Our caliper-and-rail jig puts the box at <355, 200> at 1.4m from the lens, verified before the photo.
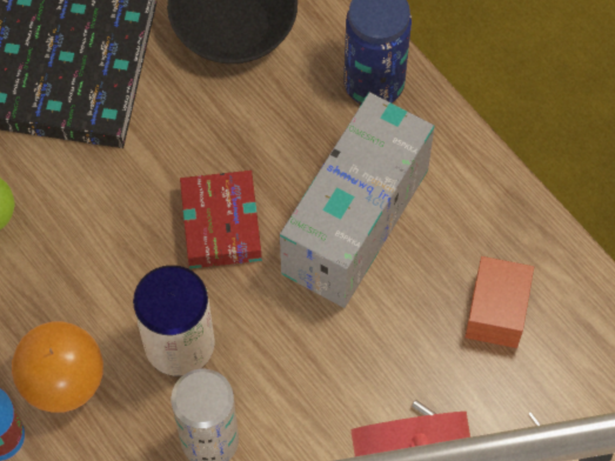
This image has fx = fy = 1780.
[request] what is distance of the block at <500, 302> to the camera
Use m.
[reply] 1.42m
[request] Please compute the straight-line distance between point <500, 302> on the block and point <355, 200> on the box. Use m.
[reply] 0.14m
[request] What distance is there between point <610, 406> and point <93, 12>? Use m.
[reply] 0.55m
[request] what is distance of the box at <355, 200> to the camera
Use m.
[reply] 1.4m
